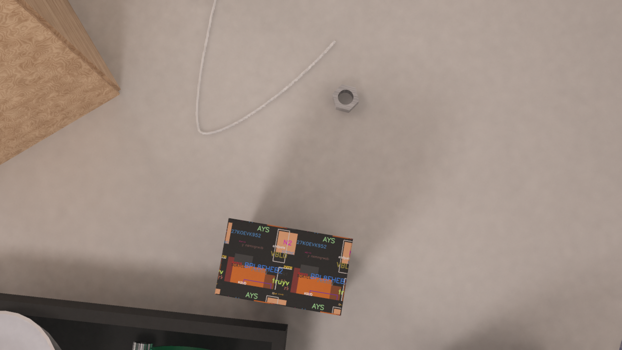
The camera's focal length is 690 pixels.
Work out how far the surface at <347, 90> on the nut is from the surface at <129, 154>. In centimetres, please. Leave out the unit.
24.6
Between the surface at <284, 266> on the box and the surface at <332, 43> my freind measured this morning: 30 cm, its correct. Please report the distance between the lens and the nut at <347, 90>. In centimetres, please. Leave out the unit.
74.5
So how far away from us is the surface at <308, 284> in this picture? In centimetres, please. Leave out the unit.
55.4
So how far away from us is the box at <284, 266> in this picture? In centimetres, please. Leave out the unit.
55.6
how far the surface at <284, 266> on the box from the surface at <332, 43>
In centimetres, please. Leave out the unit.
30
